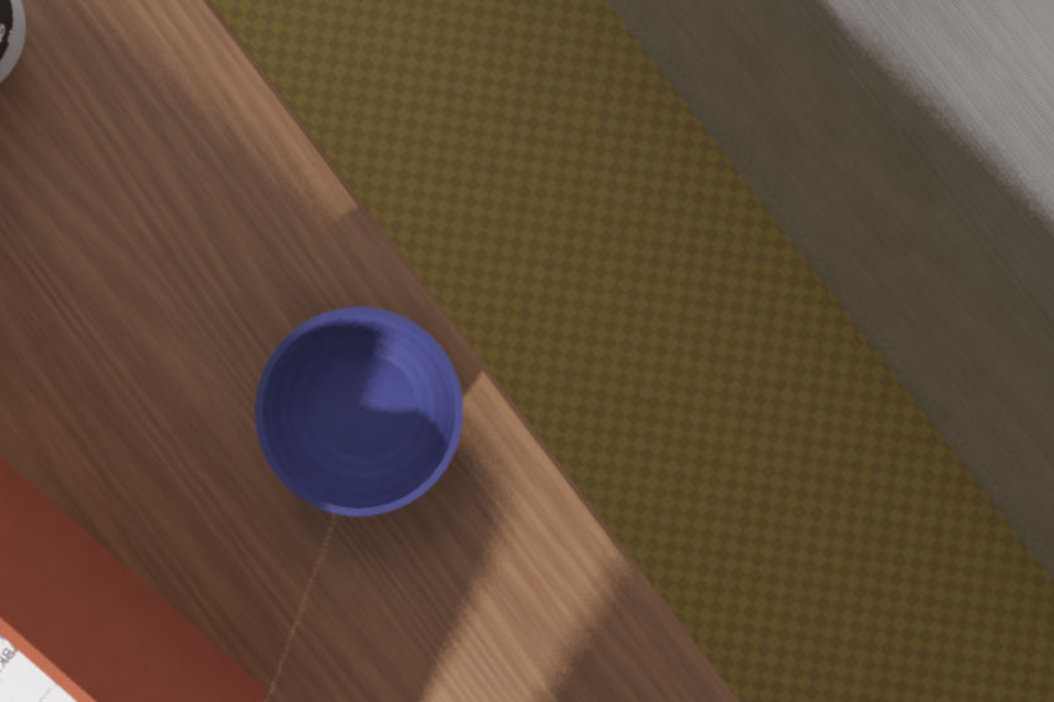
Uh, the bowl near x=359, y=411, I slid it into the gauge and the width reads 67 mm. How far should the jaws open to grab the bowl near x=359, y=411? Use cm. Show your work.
Actual size ≈ 6.7 cm, as given
No estimate is needed, so the answer is 6.7 cm.
